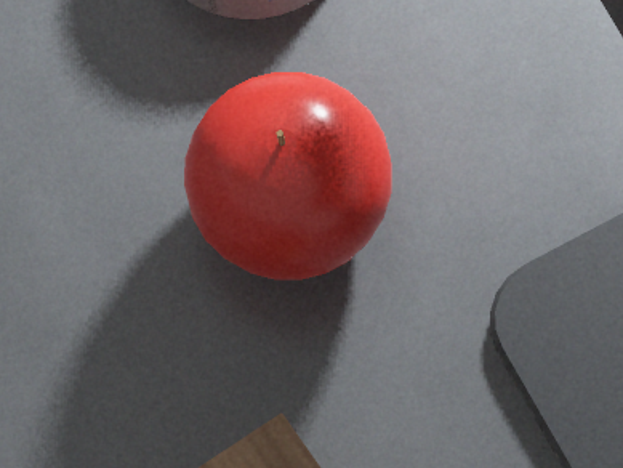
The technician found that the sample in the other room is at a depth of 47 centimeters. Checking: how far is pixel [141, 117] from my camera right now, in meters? approximately 2.06 m
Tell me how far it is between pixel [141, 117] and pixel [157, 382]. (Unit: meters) approximately 0.11 m
